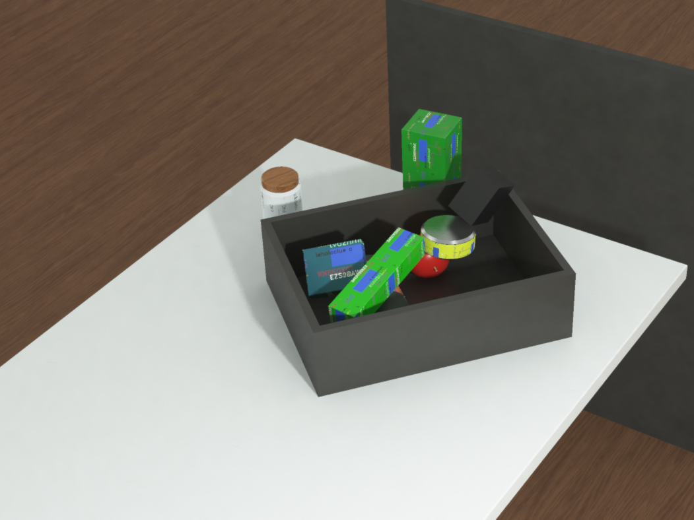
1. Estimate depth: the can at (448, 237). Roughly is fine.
2.2 m.
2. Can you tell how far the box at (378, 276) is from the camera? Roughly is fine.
I'd say 2.1 m.
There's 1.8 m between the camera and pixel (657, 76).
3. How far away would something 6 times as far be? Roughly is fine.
That would be 10.8 m.
